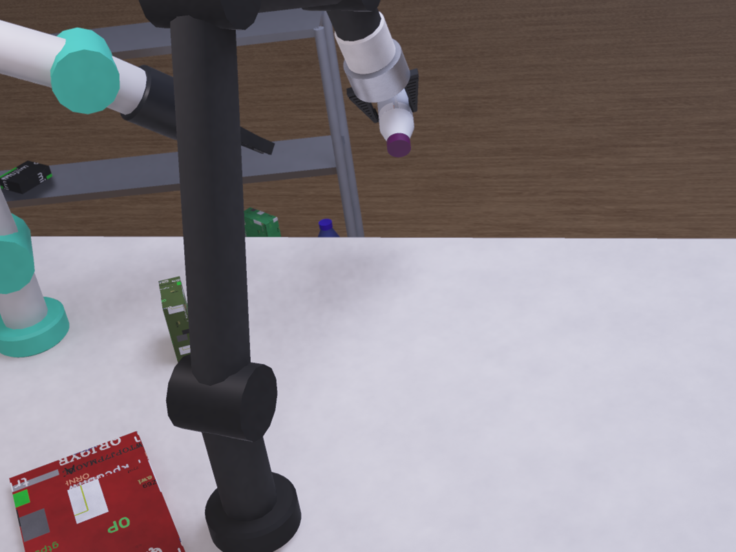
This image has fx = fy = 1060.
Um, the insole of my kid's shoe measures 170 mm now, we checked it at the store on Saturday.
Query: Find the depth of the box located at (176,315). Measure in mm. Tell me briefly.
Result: About 1345 mm.
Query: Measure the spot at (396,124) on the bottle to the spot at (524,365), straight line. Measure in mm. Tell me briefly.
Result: Straight line: 340 mm.
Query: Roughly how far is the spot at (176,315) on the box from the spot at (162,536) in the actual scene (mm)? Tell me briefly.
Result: It's about 325 mm.
